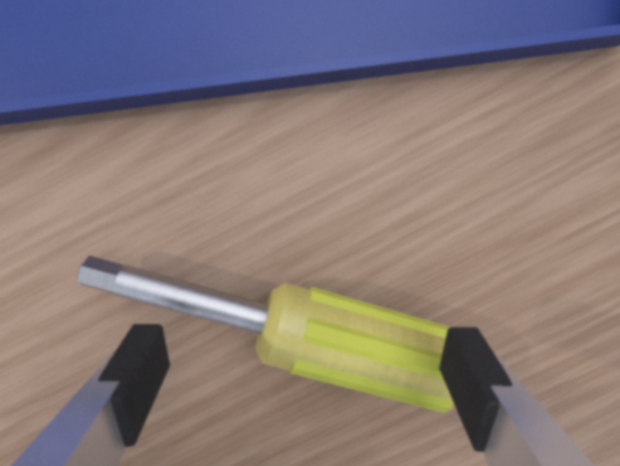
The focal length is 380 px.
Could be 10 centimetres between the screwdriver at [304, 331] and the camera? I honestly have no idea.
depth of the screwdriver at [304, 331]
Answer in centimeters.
9.7 cm.
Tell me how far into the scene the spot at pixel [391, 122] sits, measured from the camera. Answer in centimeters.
11.6 cm.
